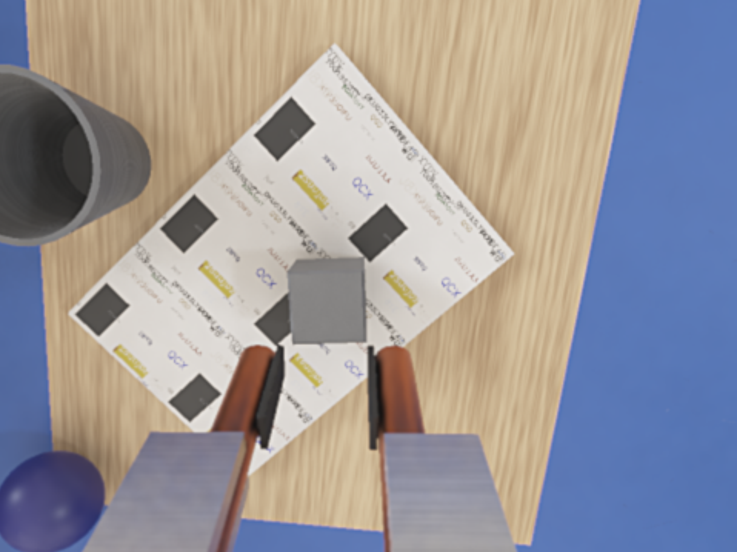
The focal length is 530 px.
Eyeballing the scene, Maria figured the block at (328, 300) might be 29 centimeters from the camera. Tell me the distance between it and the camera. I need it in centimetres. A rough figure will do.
25 centimeters.
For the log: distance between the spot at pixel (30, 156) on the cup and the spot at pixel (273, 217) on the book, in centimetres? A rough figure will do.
12 centimeters.
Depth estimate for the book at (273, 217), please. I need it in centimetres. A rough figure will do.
28 centimeters.
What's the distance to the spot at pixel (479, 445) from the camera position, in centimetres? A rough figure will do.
12 centimeters.
